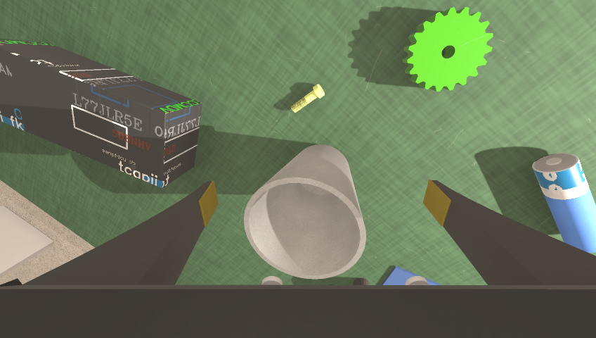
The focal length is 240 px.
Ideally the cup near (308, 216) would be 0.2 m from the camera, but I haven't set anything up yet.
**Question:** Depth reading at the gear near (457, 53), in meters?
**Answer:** 0.136 metres.

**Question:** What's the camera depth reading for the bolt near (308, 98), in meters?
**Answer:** 0.173 metres.

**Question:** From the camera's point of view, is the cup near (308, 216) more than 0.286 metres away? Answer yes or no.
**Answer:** No.

